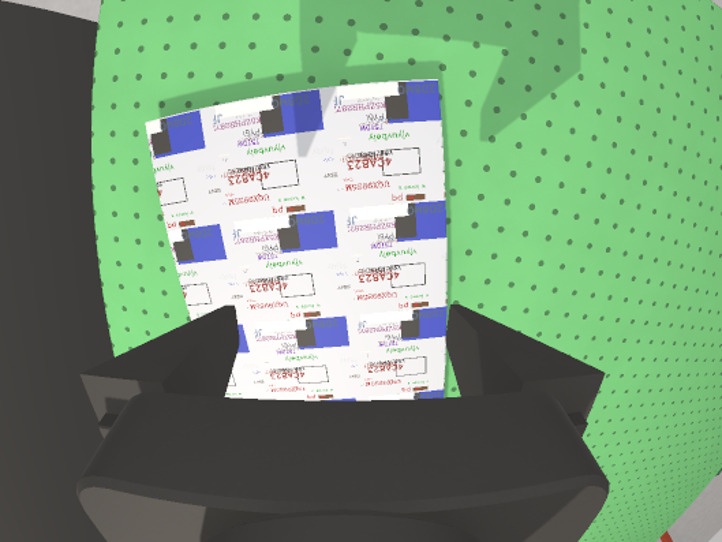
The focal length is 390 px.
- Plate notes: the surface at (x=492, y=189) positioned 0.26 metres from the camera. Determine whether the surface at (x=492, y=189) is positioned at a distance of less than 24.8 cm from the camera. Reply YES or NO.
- NO
